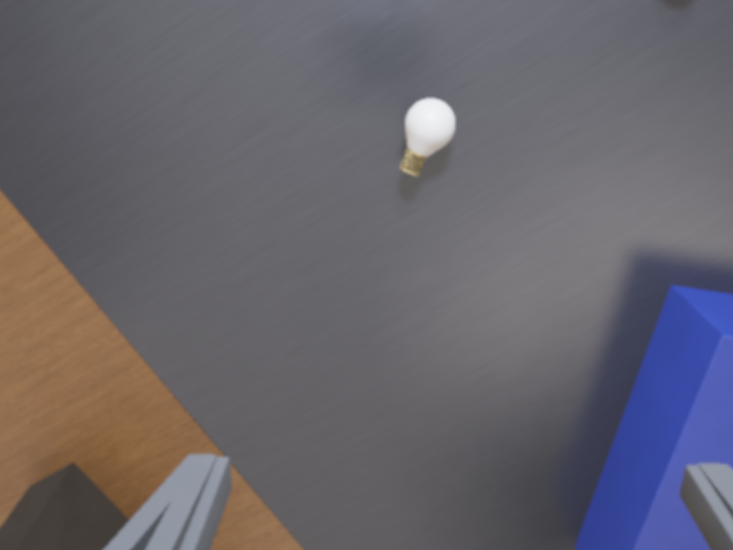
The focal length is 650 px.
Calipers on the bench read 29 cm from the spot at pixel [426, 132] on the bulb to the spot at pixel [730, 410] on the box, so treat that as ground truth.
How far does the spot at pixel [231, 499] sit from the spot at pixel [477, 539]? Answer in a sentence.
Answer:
It comes to 164.3 cm.
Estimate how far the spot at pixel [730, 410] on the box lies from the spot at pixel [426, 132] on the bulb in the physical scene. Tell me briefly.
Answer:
Using the given value, 29 cm.
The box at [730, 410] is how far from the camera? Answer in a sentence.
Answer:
The camera is 45.3 cm from the box at [730, 410].
